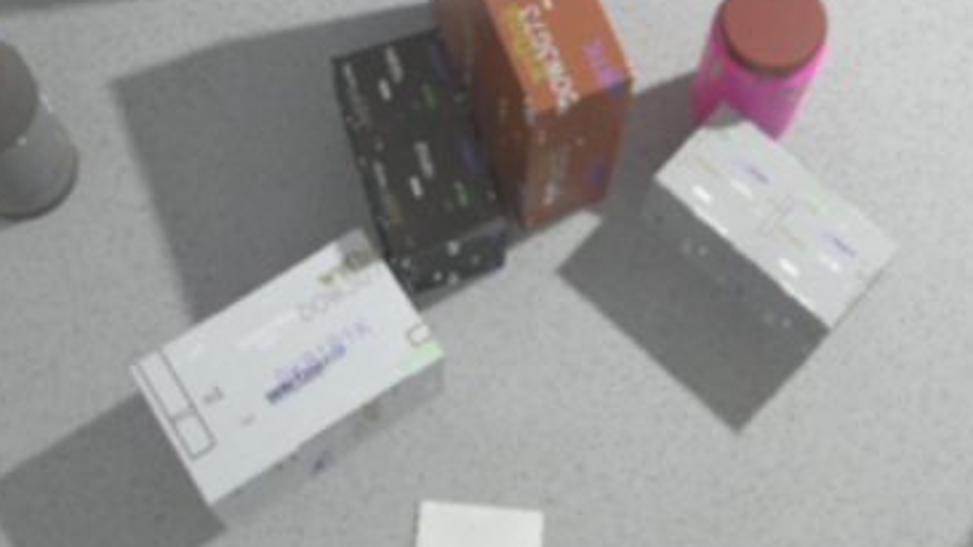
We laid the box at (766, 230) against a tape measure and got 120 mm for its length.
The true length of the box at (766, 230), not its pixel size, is 120 mm.
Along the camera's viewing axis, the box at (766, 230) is 952 mm out.
